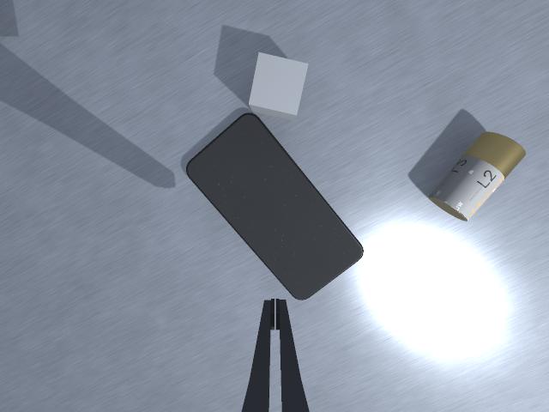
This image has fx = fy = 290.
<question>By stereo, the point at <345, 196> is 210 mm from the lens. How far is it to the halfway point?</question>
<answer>105 mm</answer>
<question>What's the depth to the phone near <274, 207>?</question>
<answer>Roughly 205 mm</answer>
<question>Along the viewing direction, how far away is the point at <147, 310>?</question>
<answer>Roughly 228 mm</answer>
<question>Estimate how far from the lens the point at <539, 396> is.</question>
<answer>Roughly 237 mm</answer>
